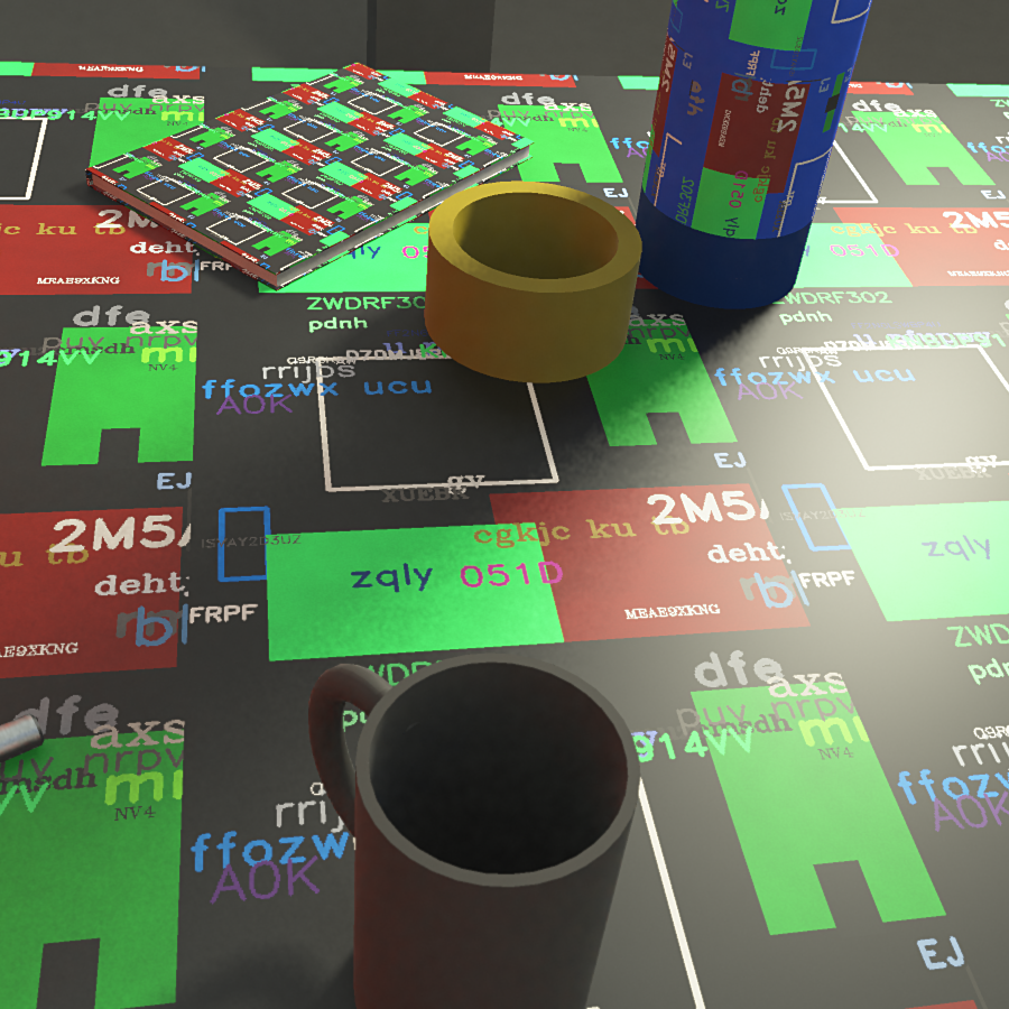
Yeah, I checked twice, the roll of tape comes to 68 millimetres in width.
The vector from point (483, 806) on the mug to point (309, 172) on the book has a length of 310 millimetres.
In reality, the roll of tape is 68 millimetres wide.
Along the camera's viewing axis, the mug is 268 millimetres out.
